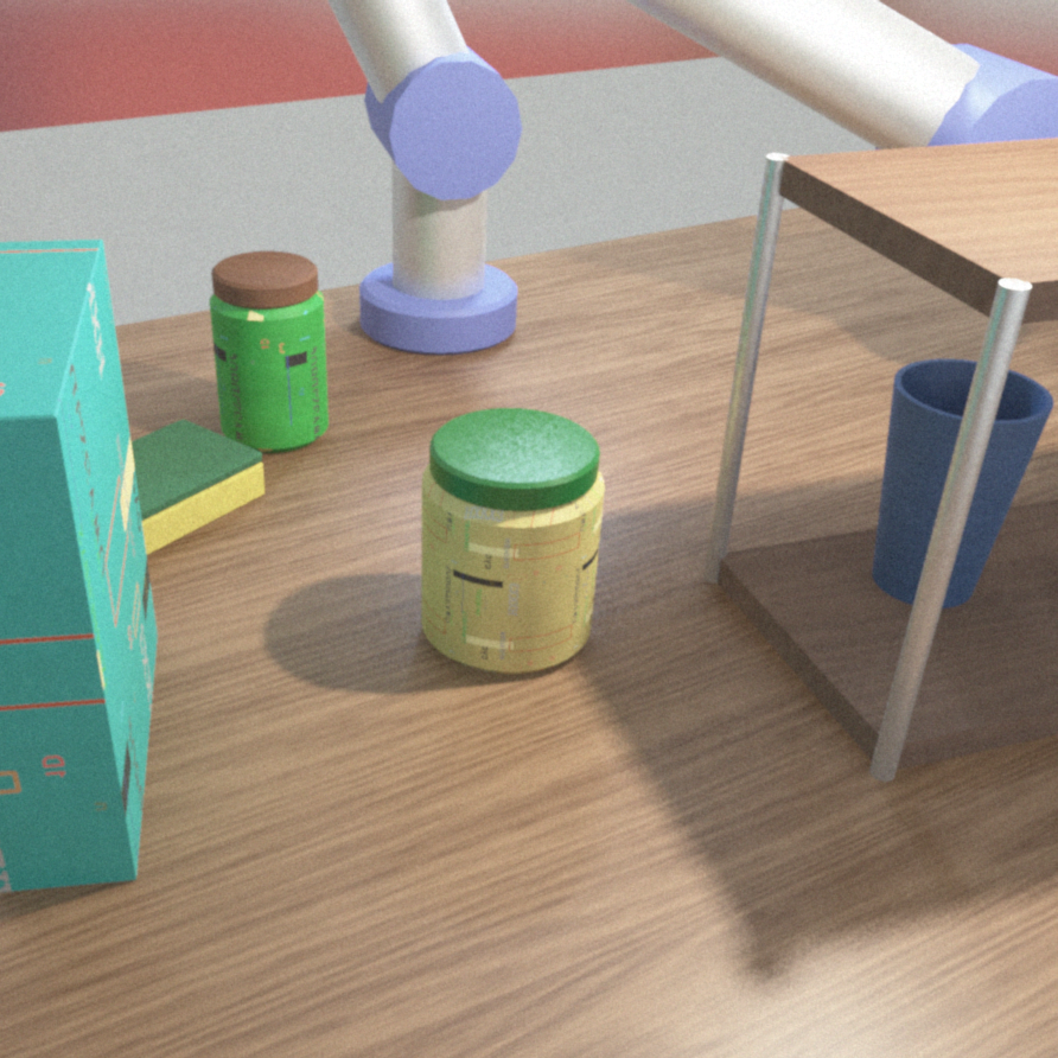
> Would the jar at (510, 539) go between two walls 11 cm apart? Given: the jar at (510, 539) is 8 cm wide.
Yes.
